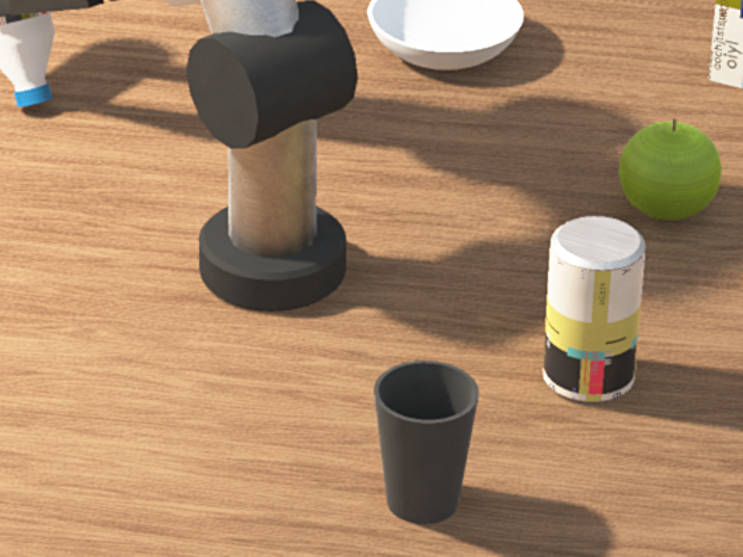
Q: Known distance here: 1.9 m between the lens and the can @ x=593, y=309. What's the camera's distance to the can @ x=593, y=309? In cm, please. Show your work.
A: Distance = 190.0 cm (from the question)
There's nothing to calculate: the depth is 190.0 cm.
